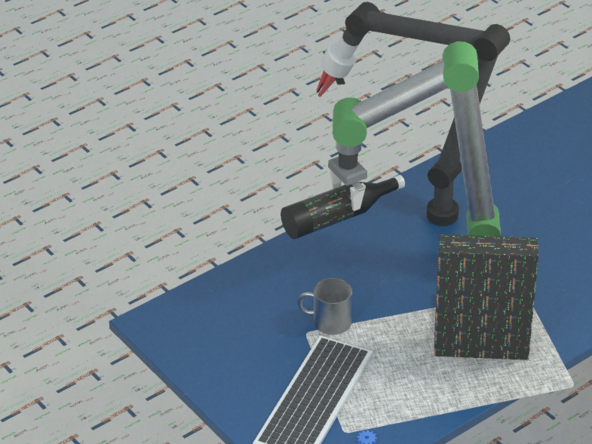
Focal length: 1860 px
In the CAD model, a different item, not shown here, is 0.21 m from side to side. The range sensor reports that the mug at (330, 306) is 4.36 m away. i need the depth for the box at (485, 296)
4.23 m

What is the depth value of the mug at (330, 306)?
4.36 m

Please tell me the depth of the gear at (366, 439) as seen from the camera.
4.15 m

